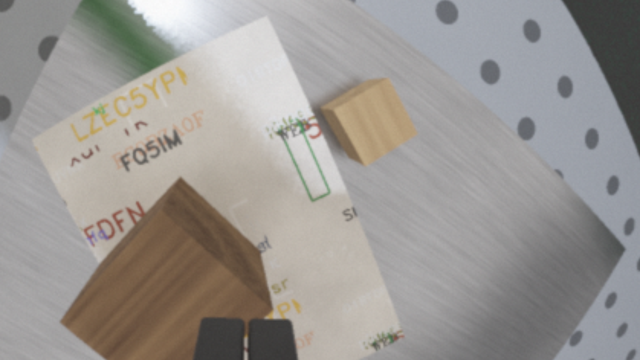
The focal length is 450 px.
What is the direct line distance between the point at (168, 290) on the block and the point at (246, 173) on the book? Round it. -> 7 cm
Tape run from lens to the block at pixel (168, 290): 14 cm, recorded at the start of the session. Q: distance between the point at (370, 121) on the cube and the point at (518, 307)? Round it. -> 16 cm
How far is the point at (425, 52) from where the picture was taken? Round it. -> 22 cm
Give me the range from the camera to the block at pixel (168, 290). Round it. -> 14 cm
